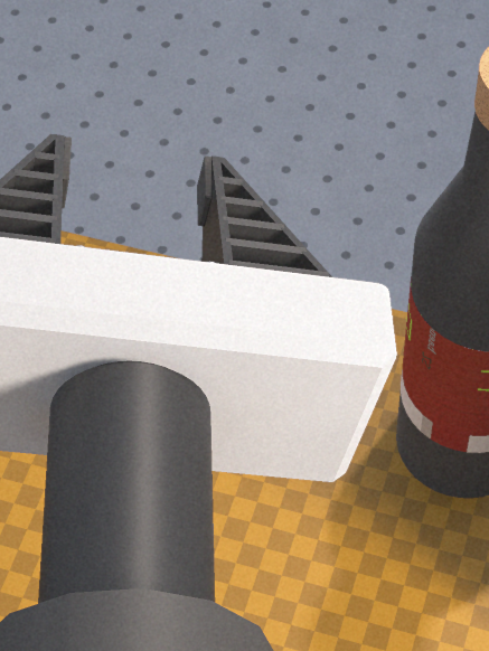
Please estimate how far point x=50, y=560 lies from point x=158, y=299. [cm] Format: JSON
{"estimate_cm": 7.1}

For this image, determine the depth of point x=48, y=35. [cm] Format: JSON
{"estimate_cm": 209.1}

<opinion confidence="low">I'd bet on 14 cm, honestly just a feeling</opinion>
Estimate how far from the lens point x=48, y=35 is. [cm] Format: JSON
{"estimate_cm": 209.1}

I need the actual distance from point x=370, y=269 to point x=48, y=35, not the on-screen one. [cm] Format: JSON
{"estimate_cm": 57.7}

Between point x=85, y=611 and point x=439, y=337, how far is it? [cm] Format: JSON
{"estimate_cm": 27.7}

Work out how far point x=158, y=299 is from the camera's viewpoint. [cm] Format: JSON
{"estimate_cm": 38.2}

